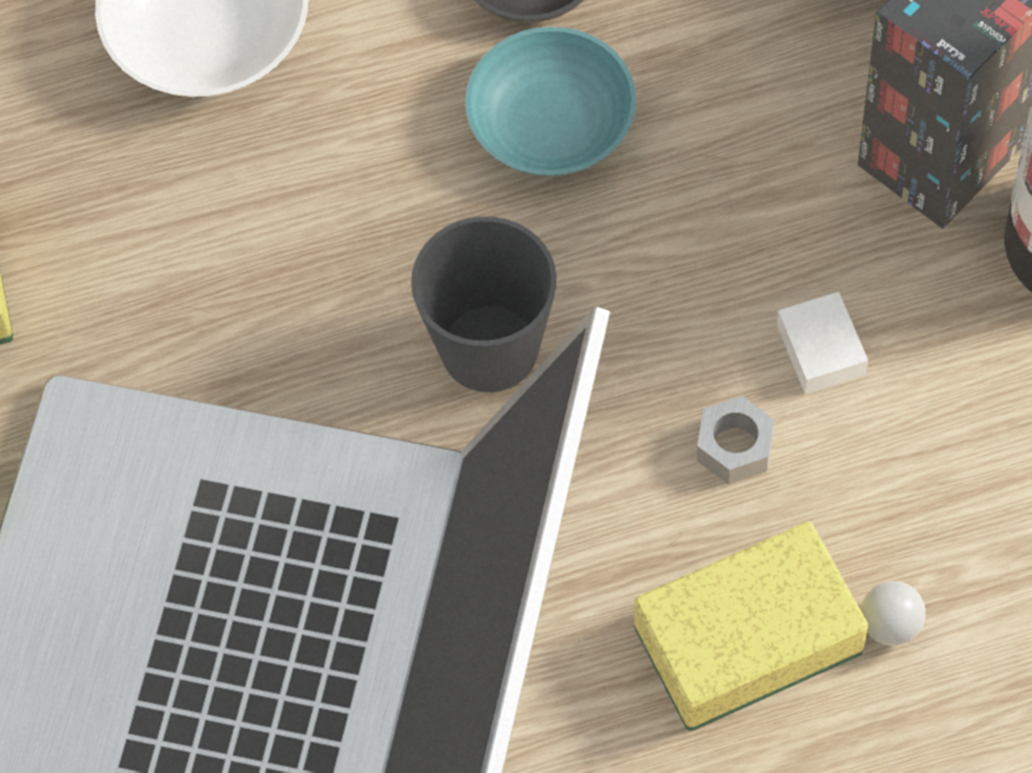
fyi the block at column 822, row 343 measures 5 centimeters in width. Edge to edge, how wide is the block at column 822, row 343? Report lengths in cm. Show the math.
True span ~ 5.0 cm, as given
Answer: 5.0 cm
